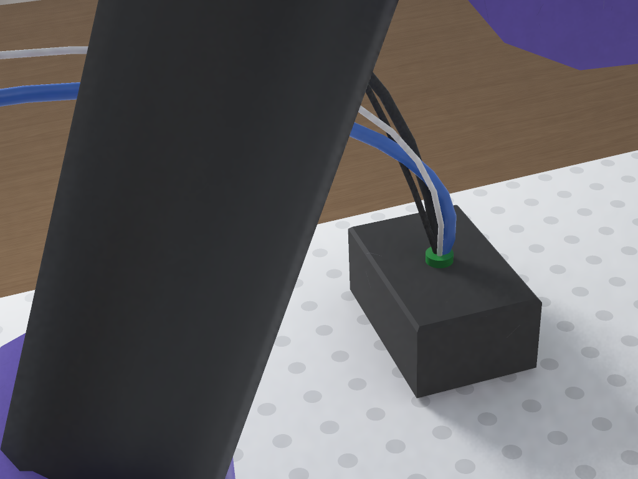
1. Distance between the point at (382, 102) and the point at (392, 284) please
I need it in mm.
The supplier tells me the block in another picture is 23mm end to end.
around 97mm
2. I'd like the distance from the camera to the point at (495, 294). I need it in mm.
around 553mm
